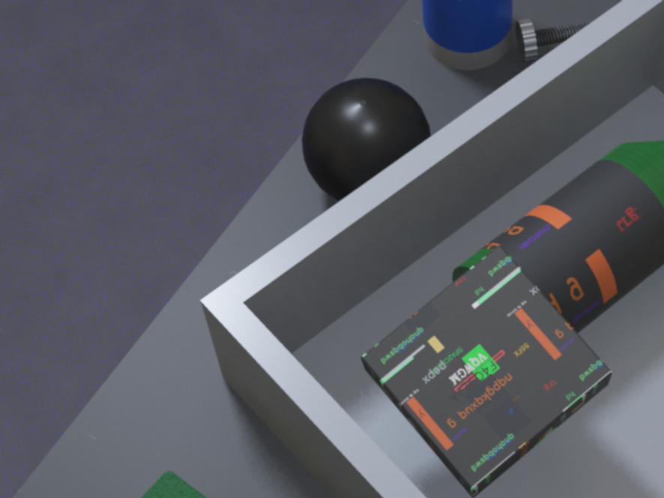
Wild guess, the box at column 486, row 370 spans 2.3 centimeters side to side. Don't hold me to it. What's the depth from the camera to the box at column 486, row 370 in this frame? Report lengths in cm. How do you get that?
Real span ≈ 8.2 cm
Edge pixels: (415, 429), (557, 309)
Span in the image = √((557 − 415)² + (429 − 309)²) = 186 px
Focal length ≈ 1600 px
Depth = focal length × real span / span in the image = 1600 × 8.2 / 186 = 70.5 cm
